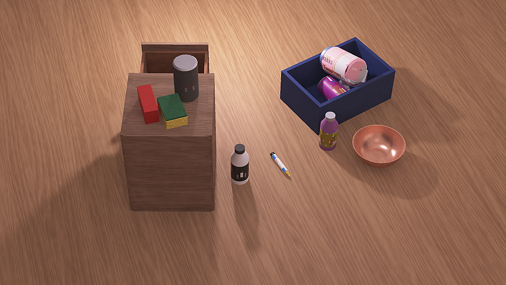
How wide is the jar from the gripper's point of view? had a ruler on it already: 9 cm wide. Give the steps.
True size = 9.0 cm (from the question)
No estimate is needed, so the answer is 9.0 cm.
